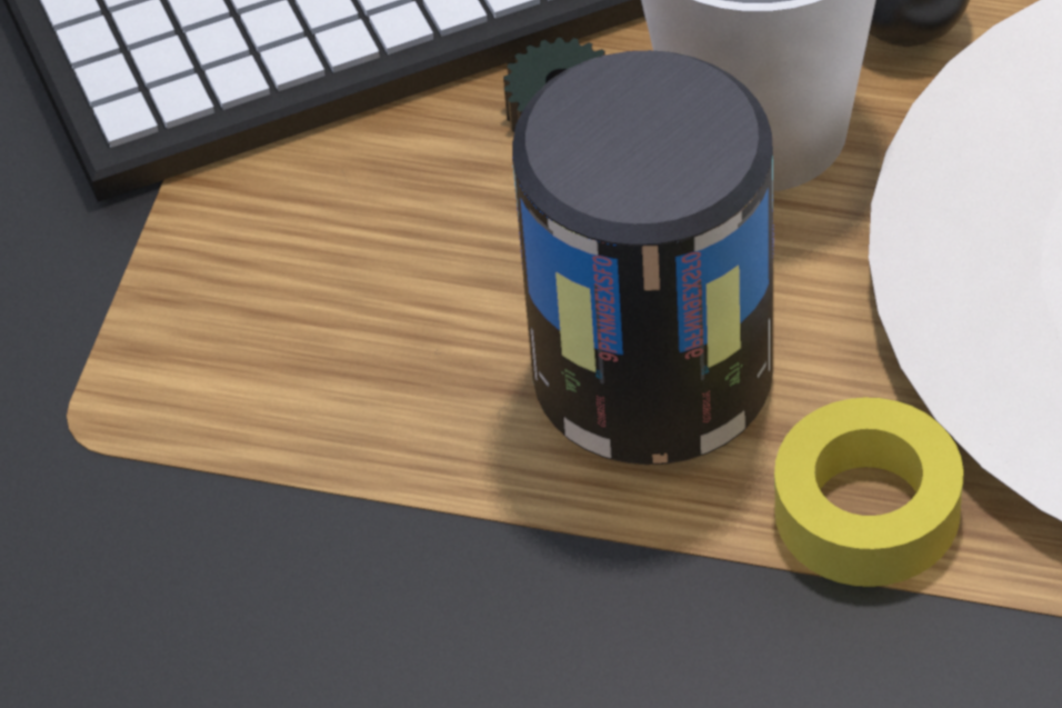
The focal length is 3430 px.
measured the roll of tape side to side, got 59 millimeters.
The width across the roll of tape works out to 59 millimeters.
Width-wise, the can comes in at 78 millimeters.
